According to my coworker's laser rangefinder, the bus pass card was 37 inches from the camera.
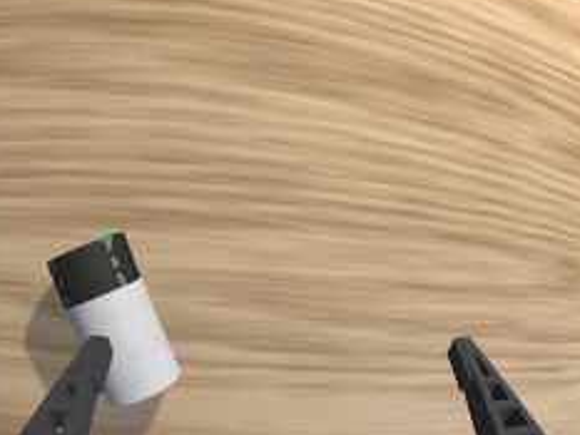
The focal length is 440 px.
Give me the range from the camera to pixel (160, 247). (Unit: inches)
7 inches

